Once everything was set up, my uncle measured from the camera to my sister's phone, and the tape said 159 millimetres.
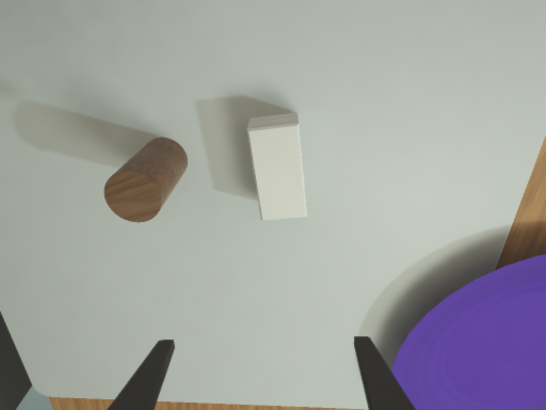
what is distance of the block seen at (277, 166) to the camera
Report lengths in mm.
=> 218
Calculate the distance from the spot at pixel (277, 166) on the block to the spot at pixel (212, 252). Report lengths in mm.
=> 102
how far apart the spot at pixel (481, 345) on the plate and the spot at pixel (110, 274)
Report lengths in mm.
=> 323
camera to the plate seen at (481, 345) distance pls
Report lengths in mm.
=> 315
